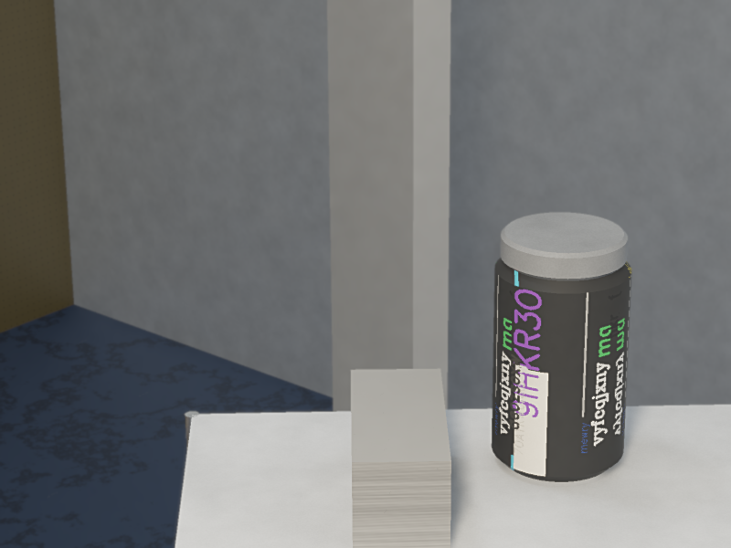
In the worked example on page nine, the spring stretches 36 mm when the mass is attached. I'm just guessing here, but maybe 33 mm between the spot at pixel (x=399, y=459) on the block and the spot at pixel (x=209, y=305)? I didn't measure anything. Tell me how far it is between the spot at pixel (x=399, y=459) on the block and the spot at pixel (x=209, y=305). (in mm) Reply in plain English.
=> Measured in 3D, the distance from the spot at pixel (x=399, y=459) on the block to the spot at pixel (x=209, y=305) is 3732 mm.
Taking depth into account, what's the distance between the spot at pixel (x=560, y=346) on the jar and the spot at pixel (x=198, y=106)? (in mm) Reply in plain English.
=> The straight-line distance between the spot at pixel (x=560, y=346) on the jar and the spot at pixel (x=198, y=106) is 3547 mm.
